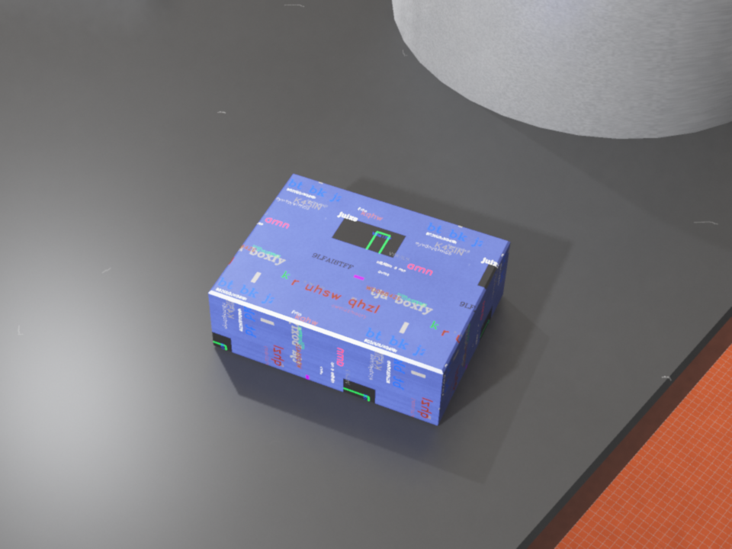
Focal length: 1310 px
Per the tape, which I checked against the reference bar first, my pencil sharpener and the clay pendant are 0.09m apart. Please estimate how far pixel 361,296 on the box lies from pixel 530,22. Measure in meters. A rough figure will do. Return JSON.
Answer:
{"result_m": 0.15}
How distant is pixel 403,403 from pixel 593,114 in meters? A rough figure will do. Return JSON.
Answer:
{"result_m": 0.17}
